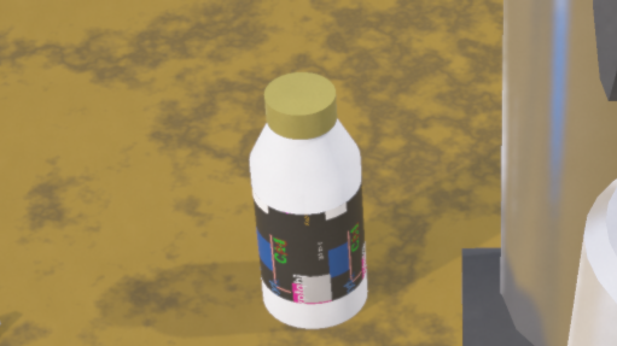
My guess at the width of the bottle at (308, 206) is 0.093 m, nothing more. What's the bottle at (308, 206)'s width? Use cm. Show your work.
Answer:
Distance ≈ 88.9 cm
Endpoints: (254, 204), (361, 196)
Apparent span = sqrt((361 - 254)^2 + (204 - 196)^2) = 107 px
Focal length ≈ 2050 px
True span = distance * apparent span / focal length = 88.9 * 107 / 2050 = 4.6 cm
